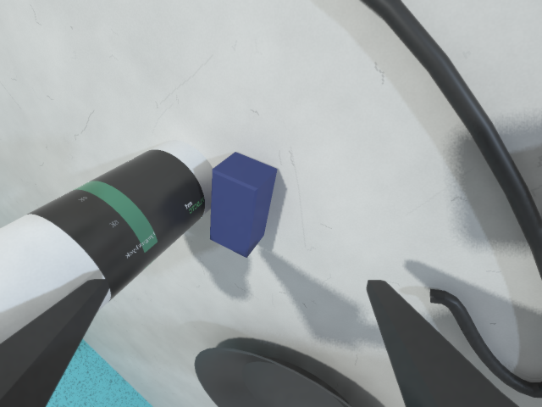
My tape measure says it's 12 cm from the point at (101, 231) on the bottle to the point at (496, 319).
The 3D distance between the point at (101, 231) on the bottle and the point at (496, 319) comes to 12 cm.
